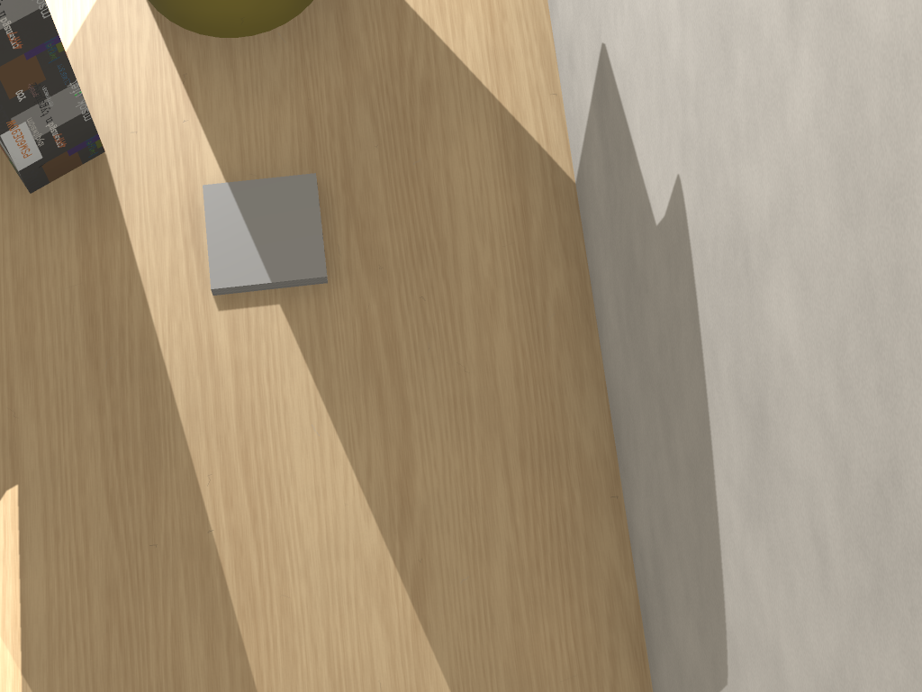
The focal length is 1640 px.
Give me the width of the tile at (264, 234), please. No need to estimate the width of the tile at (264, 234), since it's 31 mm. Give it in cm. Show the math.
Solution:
Real size ≈ 3.1 cm (given)
So the width is 3.1 cm.
